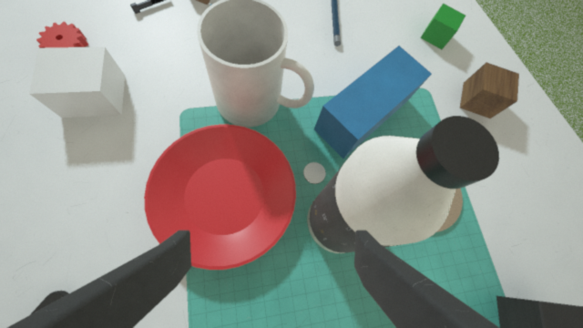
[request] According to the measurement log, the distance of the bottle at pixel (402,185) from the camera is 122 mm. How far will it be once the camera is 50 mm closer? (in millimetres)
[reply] 72 mm
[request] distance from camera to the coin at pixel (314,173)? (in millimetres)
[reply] 279 mm
